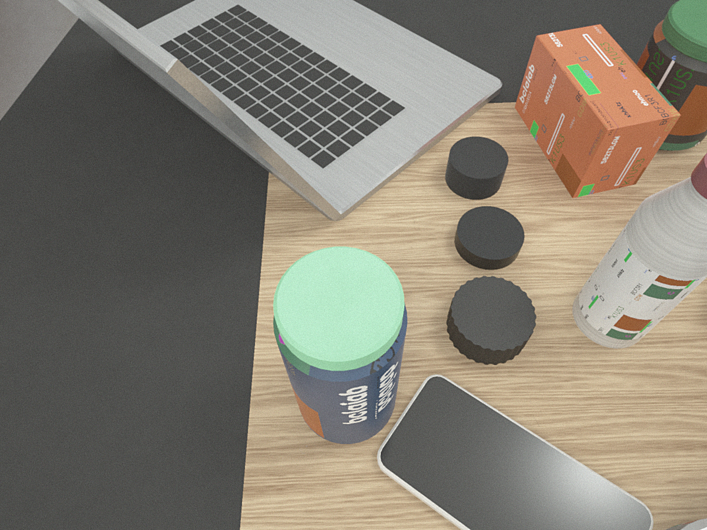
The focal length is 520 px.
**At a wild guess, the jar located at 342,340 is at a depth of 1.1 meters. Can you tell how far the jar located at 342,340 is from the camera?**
0.234 meters.

